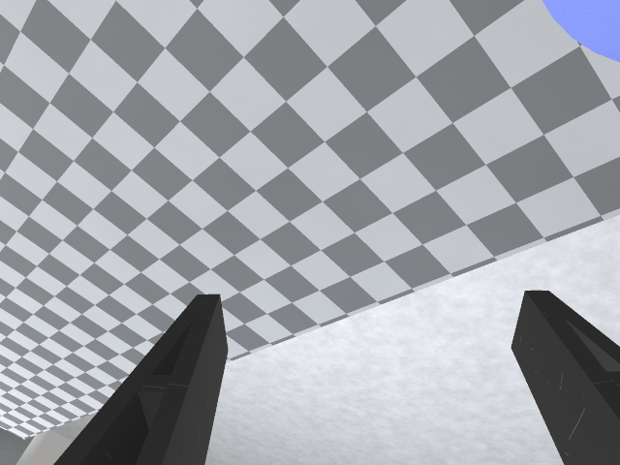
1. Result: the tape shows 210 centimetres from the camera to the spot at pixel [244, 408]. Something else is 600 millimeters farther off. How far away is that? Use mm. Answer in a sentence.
Going by the figure you gave, it's 2700 millimeters.
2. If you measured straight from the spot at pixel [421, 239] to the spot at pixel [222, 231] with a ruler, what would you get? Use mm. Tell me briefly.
Straight line: 103 millimeters.
